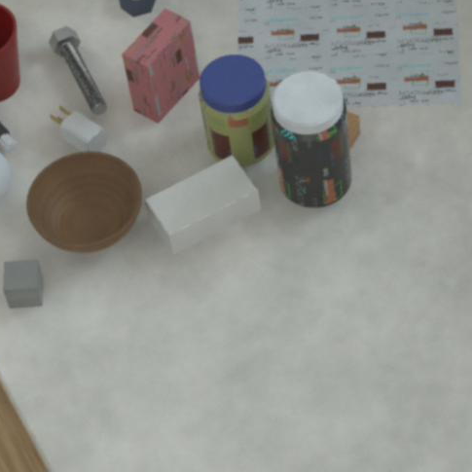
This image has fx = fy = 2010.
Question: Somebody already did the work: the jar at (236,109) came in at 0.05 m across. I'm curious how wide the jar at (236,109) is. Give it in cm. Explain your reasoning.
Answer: Actual size = 5.0 cm, as given
No estimate is needed, so the answer is 5.0 cm.
